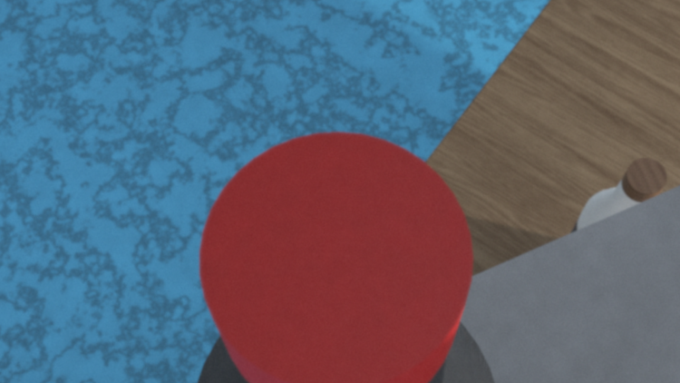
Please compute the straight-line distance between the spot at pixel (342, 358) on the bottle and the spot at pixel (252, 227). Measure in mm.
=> approx. 18 mm
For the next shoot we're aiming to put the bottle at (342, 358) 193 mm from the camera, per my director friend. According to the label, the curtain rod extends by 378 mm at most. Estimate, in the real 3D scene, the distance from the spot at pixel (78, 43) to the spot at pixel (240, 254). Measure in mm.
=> approx. 2138 mm
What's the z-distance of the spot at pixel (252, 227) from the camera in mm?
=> approx. 115 mm
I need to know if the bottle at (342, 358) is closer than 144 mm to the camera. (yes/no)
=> yes
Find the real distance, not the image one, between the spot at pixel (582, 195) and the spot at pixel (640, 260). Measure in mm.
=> approx. 694 mm
